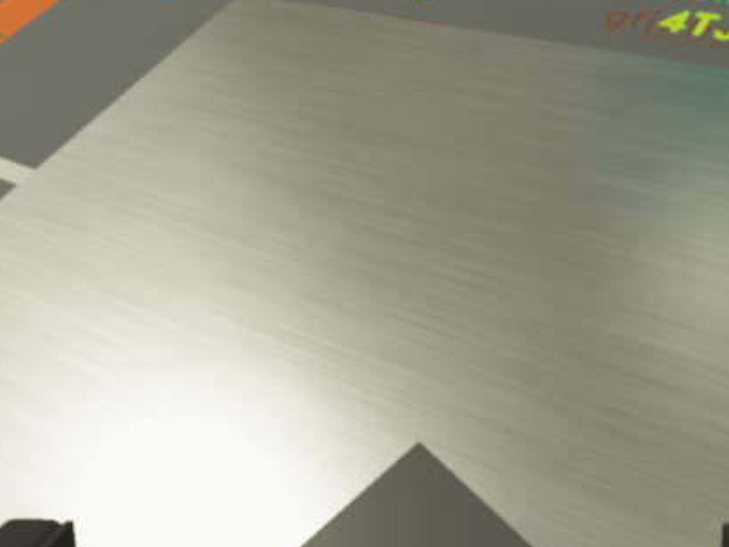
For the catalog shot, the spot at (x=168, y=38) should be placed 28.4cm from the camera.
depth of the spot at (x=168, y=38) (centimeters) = 35.7
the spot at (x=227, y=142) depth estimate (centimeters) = 29.8
